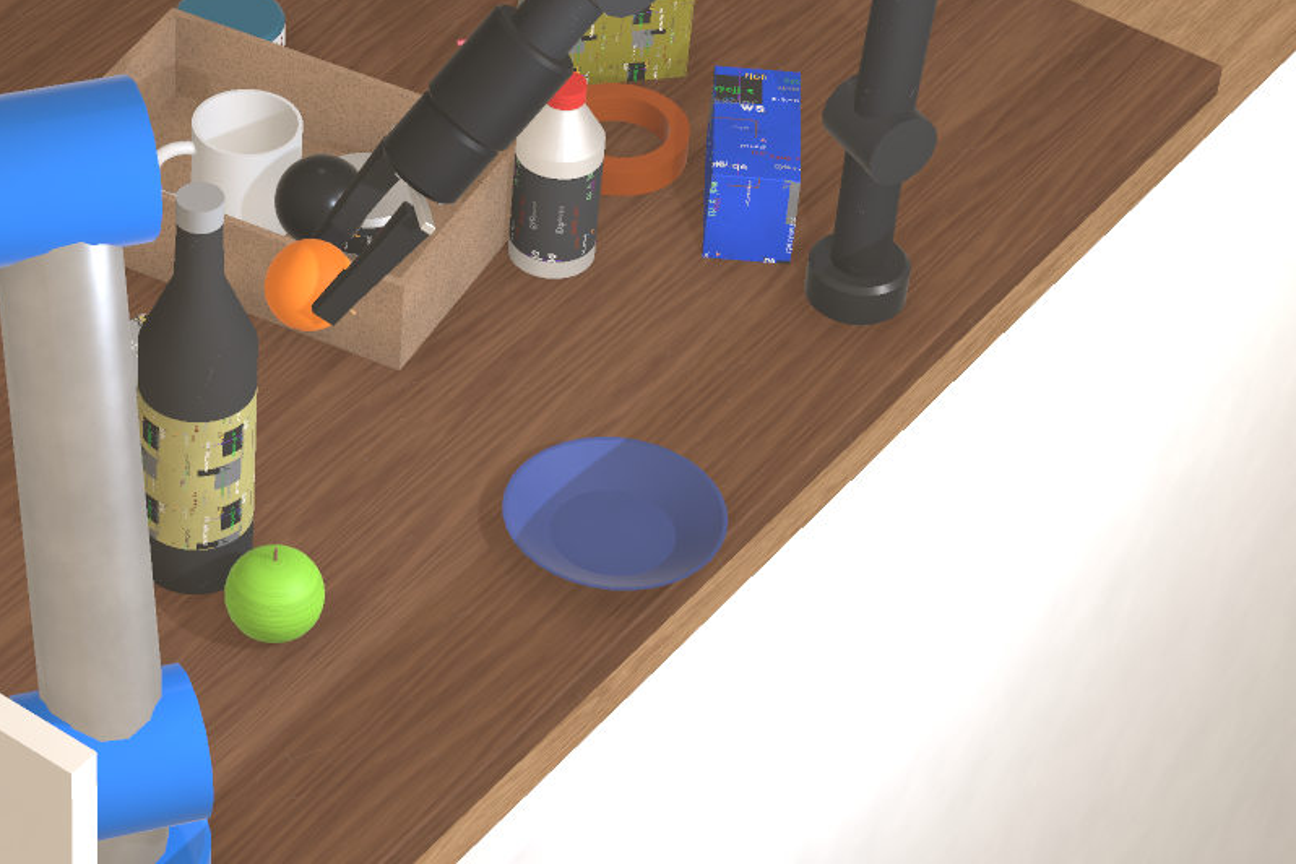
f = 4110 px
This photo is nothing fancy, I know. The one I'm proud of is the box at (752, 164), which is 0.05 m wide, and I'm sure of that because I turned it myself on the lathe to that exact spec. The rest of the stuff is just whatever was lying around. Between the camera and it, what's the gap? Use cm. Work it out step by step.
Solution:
Physical span ≈ 5.0 cm (as stated)
Endpoints: (705, 164), (799, 166)
Span in pixels = sqrt((799 - 705)^2 + (166 - 164)^2) = 94 px
Depth = focal length * physical span / span in pixels = 4110 * 5.0 / 94 = 218.6 cm
